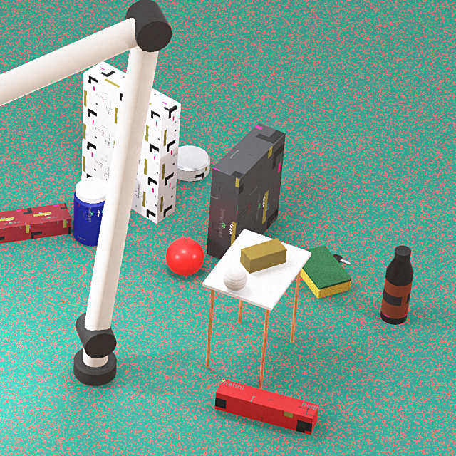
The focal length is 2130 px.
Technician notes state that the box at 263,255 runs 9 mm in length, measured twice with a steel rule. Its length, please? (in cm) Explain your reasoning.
9 mm can't be right, so I'll go by the picture.
Distance from the camera ≈ 380.9 cm
Edge pixels: (240, 262), (286, 248)
Apparent size = √((286 − 240)² + (262 − 248)²) = 48 px
Actual size = distance from the camera × apparent size ÷ focal length = 380.9 × 48 ÷ 2130 = 8.6 cm
